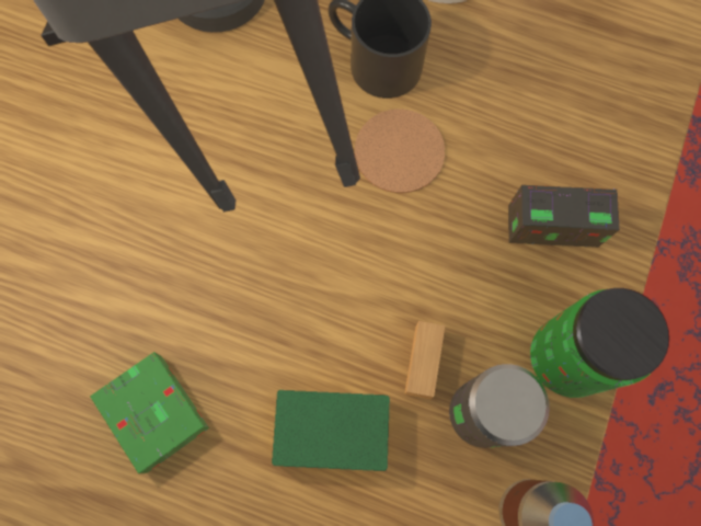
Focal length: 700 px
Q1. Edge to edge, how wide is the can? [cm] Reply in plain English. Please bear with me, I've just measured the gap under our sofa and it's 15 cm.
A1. Measured across, the can comes to 6.5 cm.

